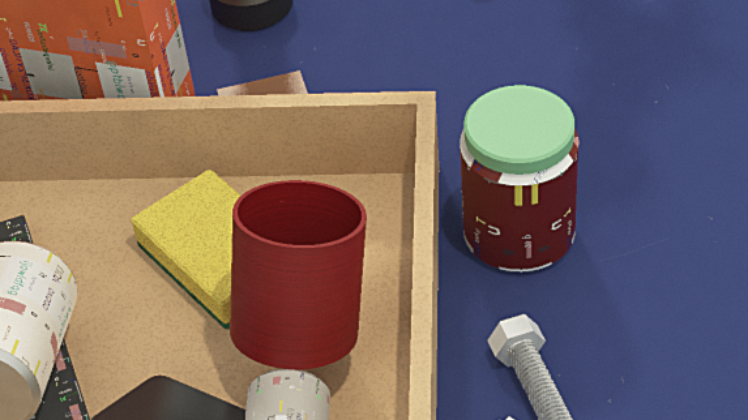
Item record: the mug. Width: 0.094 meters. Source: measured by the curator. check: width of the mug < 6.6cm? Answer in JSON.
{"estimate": false}
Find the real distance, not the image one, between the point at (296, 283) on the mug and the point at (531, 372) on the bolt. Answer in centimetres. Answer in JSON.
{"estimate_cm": 19.7}
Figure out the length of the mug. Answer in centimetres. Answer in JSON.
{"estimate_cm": 14.1}
